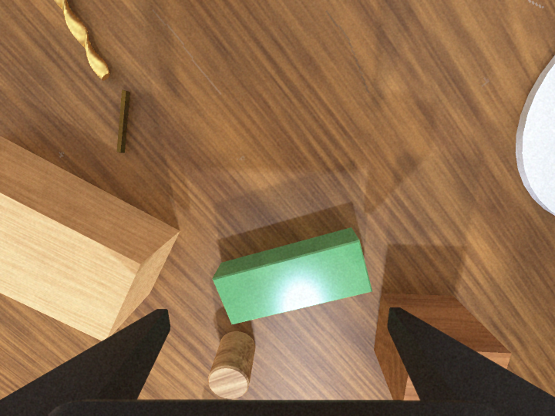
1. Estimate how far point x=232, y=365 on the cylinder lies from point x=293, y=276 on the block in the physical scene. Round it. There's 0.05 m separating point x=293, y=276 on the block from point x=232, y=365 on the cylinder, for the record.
0.05 m
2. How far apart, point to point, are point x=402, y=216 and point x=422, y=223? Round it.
0.01 m
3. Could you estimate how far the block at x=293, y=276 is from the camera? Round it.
0.11 m
